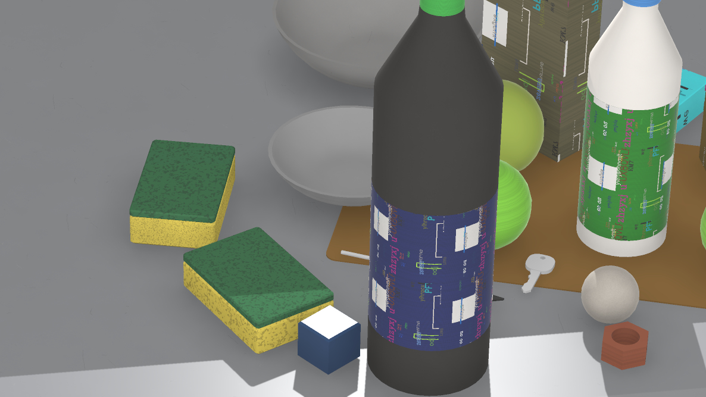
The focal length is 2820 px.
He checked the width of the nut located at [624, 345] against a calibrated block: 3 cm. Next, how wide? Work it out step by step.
Actual size ≈ 3.0 cm (from the question)
Answer: 3.0 cm
